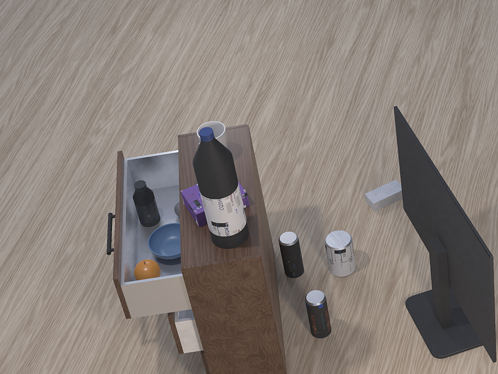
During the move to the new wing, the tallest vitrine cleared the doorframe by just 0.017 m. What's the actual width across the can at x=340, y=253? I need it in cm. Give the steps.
Depth ≈ 319.7 cm
Opposite edges: (326, 255), (353, 251)
Apparent span = √((353 − 326)² + (255 − 251)²) = 27 px
Focal length ≈ 1200 px
Actual span = depth × apparent span ÷ focal length = 319.7 × 27 ÷ 1200 = 7.2 cm
